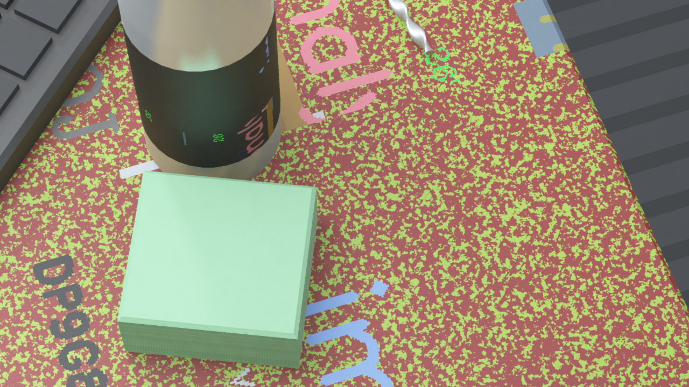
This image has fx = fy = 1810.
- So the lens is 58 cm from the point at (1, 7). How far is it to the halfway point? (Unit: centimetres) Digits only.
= 29
